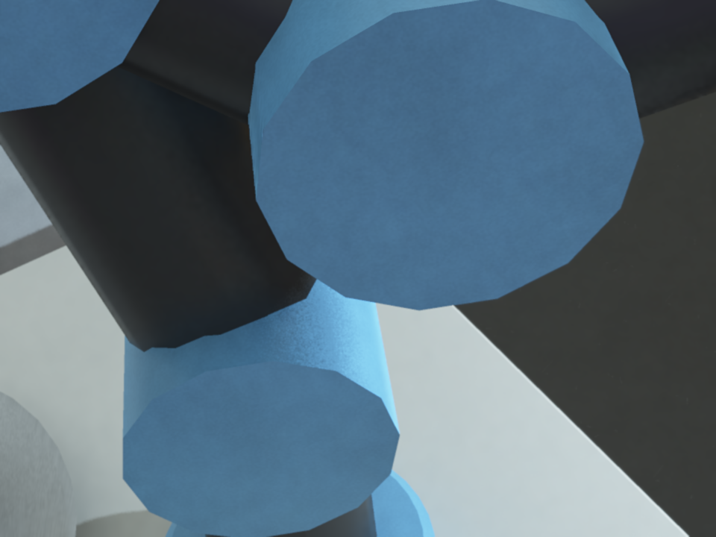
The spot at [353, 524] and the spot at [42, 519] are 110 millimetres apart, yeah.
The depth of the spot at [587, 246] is 1409 millimetres.
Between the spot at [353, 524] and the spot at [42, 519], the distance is 110 millimetres.
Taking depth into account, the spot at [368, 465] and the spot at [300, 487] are 16 millimetres apart.
